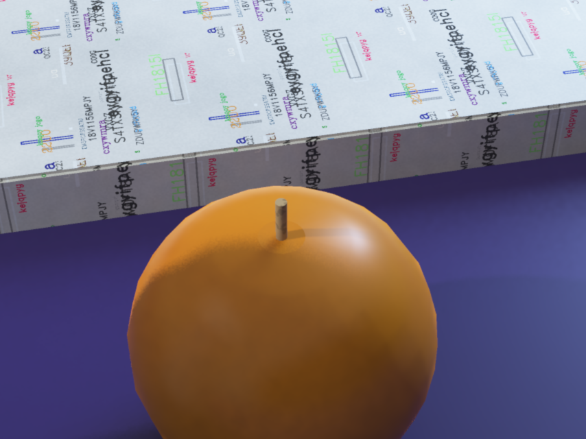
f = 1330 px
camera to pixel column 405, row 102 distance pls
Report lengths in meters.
~0.389 meters
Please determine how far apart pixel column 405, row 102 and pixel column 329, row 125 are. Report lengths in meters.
~0.025 meters
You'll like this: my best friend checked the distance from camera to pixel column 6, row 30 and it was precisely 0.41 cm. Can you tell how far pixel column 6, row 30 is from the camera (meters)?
That 0.41 cm doesn't fit this picture. I'd estimate 0.415 meters.
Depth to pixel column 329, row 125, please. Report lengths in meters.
~0.381 meters
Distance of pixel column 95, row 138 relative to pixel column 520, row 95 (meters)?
~0.125 meters
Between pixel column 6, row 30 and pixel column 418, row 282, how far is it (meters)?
~0.183 meters
